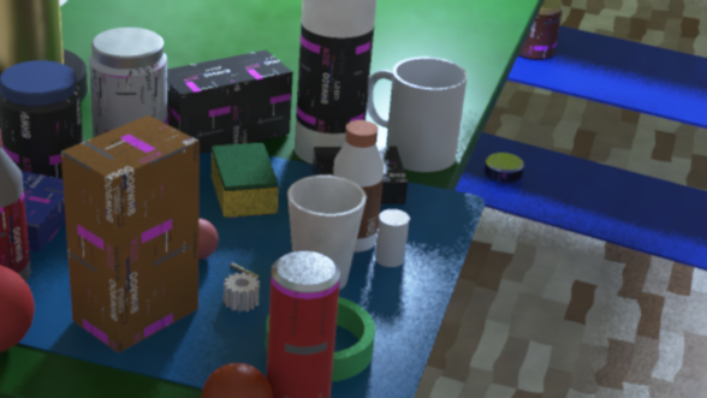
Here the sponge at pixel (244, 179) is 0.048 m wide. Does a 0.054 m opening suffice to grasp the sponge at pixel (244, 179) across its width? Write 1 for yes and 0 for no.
1
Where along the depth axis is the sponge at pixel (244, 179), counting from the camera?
0.953 m
